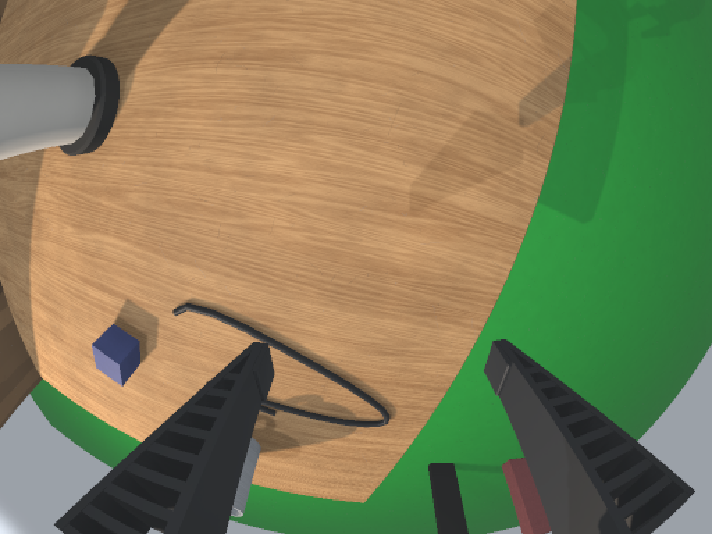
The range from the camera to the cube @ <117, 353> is 214 mm.
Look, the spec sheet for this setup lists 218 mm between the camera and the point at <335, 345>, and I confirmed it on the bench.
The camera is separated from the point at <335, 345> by 218 mm.
